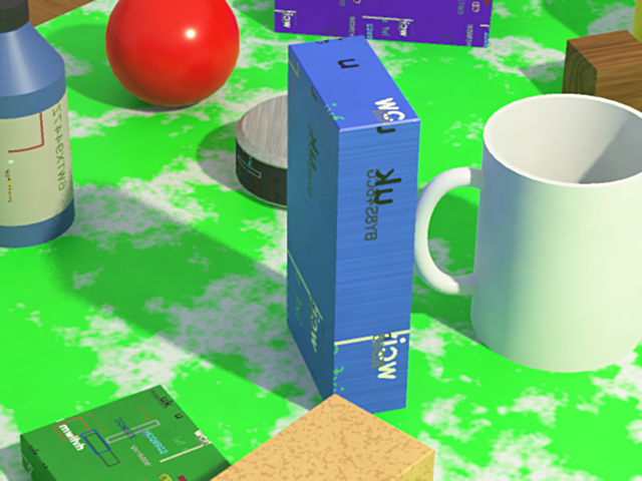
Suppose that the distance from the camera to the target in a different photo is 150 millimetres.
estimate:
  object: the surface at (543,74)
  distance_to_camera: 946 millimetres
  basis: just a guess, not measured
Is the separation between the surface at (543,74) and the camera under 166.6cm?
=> Yes
